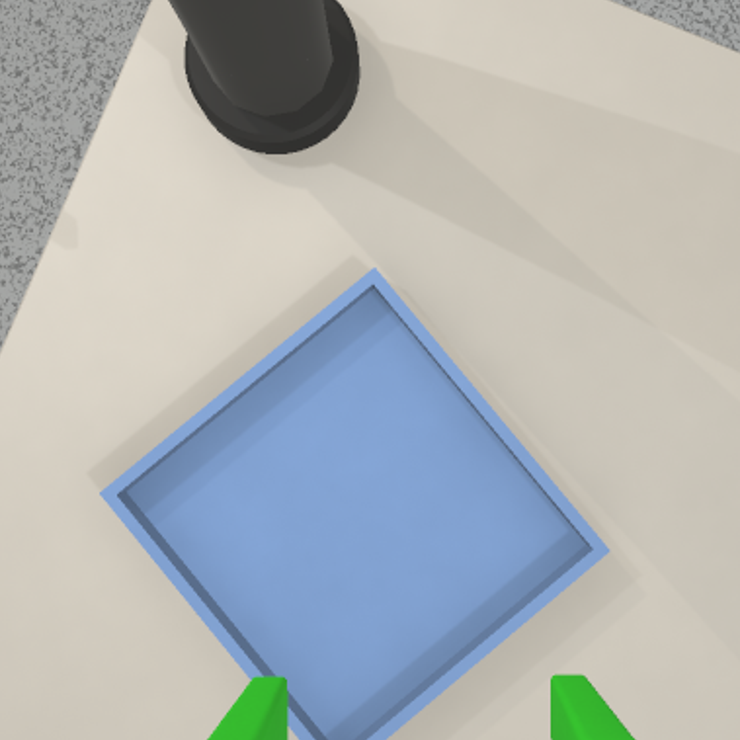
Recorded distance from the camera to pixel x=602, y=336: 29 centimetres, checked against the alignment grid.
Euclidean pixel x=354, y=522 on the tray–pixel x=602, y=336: 12.2 centimetres.
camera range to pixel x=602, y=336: 29 centimetres.
